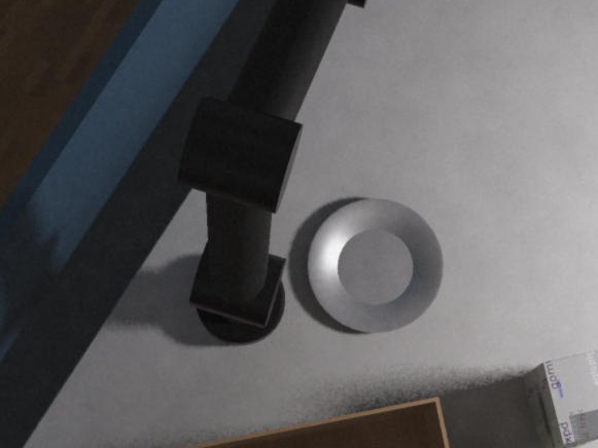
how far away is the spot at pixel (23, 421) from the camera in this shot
2.72 metres.
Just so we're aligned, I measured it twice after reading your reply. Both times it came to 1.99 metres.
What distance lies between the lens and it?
1.99 metres.
